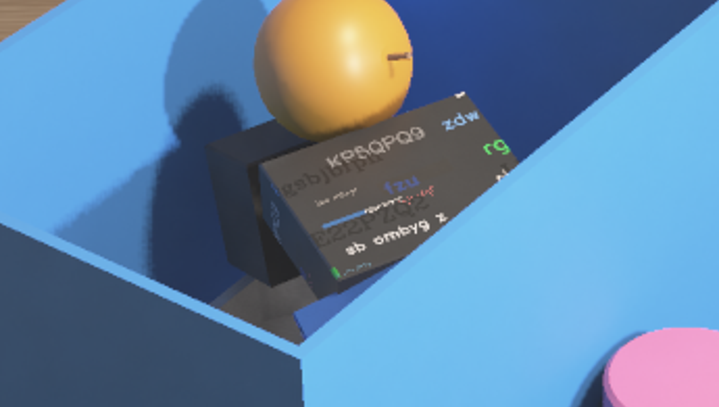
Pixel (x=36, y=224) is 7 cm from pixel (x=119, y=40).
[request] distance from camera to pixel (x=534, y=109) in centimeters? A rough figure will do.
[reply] 106 cm
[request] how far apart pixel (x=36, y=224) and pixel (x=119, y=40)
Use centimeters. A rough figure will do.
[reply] 7 cm
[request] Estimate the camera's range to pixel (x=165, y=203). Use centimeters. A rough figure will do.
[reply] 101 cm
